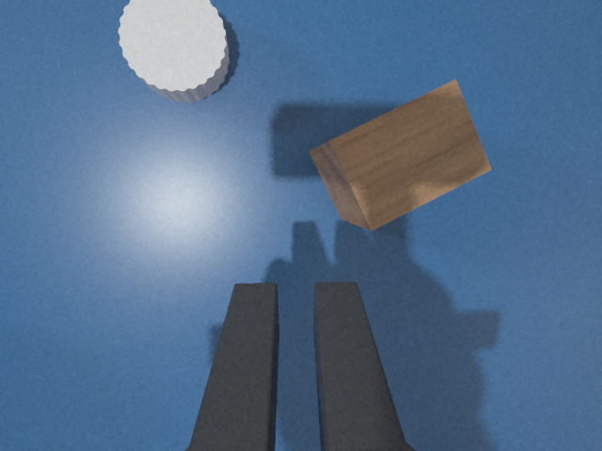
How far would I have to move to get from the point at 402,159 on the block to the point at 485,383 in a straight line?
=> ~14.3 cm
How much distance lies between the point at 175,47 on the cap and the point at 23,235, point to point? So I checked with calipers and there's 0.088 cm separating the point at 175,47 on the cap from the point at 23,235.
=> I think there's been a mix-up: it looks like 10.5 cm, not 0.088 cm.
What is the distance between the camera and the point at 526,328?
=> Depth: 20.7 cm.
